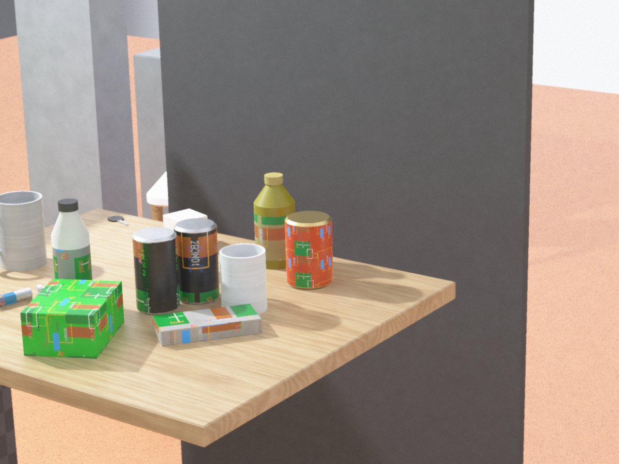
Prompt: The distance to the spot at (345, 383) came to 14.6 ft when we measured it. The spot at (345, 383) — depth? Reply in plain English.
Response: No need to estimate: it's 14.6 ft.

